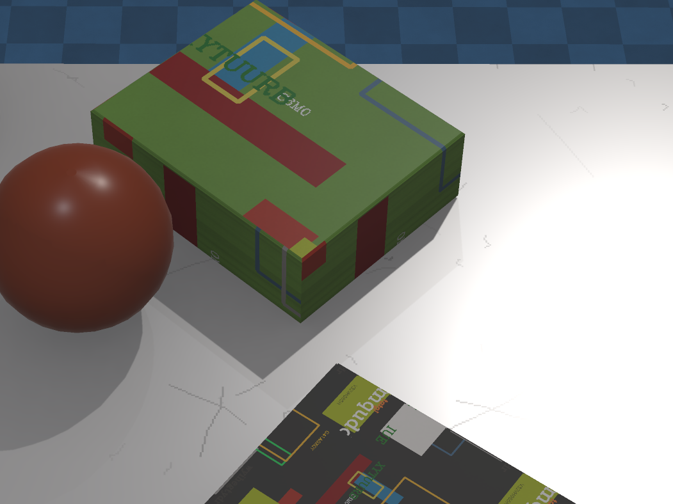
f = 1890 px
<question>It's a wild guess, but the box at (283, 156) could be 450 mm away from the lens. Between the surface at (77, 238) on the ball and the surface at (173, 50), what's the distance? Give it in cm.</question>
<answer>125.3 cm</answer>
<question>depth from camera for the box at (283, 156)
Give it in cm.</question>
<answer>59 cm</answer>
